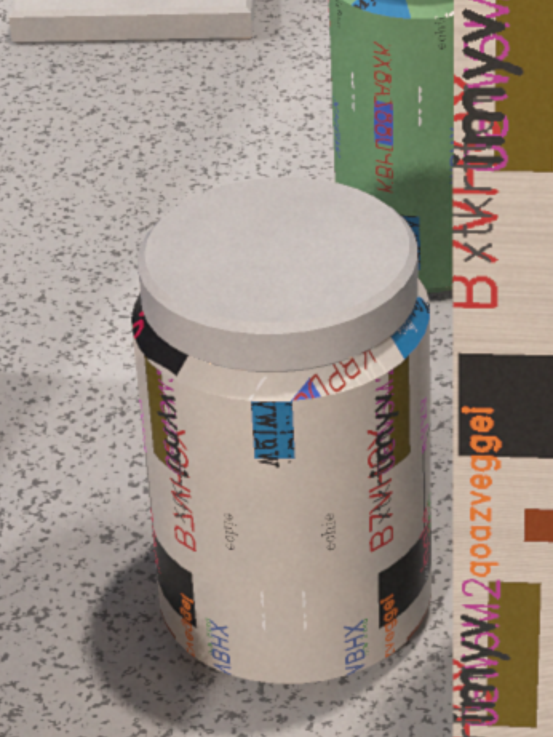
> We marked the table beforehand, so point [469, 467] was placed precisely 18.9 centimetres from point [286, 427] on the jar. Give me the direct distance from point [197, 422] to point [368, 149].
The direct distance between point [197, 422] and point [368, 149] works out to 19.5 centimetres.
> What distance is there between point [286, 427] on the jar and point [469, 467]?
Taking depth into account, point [286, 427] on the jar and point [469, 467] are 18.9 centimetres apart.
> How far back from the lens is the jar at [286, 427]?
The distance from the camera to the jar at [286, 427] is 55.1 centimetres.
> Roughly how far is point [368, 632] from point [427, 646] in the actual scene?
The distance from point [368, 632] to point [427, 646] is 2.8 centimetres.
